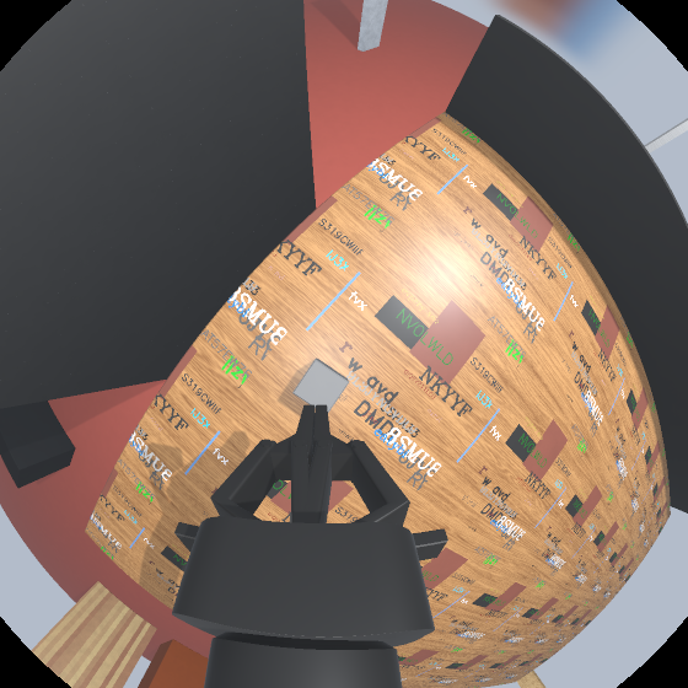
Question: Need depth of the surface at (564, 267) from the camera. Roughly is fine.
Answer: 34 cm.

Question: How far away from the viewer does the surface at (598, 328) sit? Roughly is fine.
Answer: 34 cm.

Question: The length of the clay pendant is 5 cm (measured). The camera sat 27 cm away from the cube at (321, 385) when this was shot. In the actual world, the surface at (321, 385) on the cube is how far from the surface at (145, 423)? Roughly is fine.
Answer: 26 cm.

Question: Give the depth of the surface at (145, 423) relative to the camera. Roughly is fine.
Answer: 30 cm.

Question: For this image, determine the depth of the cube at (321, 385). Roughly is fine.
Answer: 27 cm.

